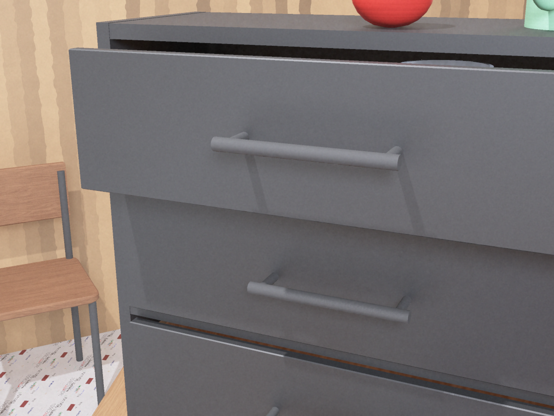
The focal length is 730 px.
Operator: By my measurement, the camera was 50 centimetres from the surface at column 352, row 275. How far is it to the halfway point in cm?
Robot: 25 centimetres
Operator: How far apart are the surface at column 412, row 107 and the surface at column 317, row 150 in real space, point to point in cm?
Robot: 5.8 centimetres
